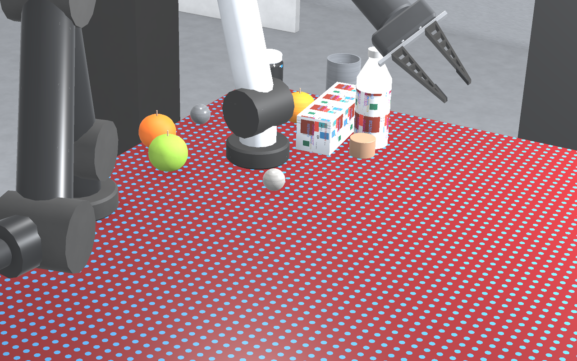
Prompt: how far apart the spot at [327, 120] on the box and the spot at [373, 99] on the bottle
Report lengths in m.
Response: 0.1 m.

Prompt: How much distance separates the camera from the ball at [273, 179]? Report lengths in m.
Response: 1.83 m.

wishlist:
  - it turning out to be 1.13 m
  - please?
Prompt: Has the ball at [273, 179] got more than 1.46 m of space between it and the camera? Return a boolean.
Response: True

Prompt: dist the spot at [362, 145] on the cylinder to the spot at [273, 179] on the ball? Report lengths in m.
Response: 0.23 m.

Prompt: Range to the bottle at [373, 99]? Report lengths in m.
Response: 1.99 m.

